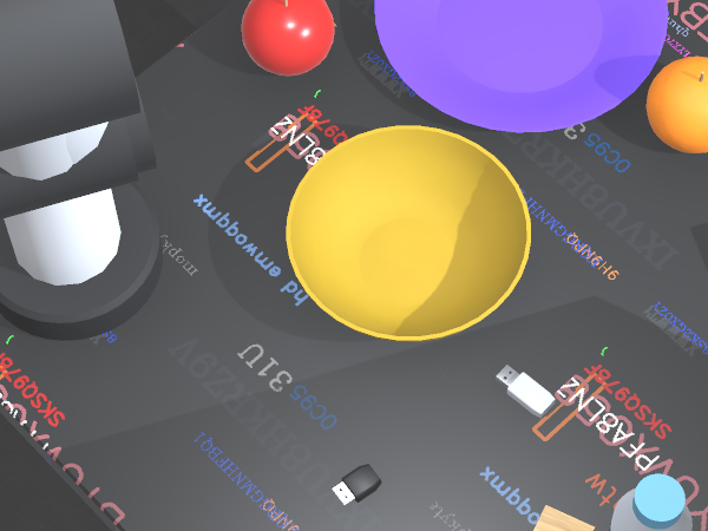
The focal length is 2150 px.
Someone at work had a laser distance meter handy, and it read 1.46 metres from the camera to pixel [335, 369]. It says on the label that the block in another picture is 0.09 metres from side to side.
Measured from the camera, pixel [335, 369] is 1.46 metres away.
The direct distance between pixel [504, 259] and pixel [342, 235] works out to 0.12 metres.
